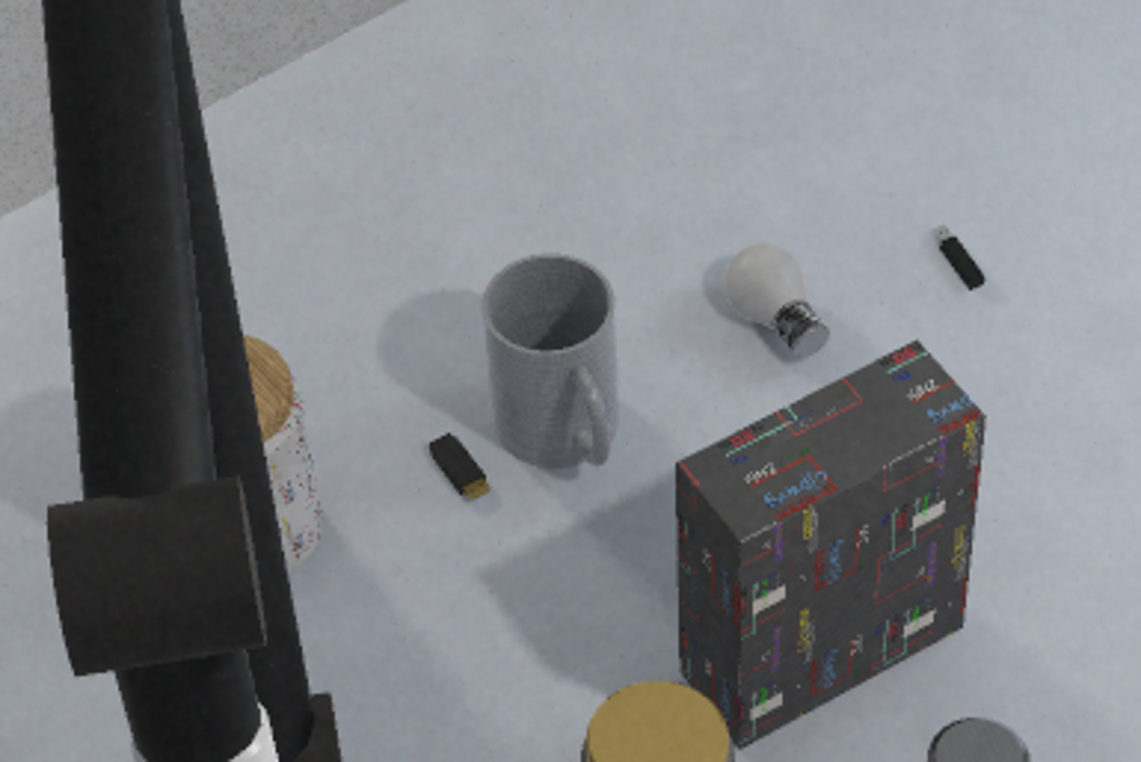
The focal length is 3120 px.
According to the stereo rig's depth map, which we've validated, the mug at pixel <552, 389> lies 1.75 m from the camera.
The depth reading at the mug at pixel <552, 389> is 1.75 m.
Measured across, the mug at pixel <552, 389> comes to 0.07 m.
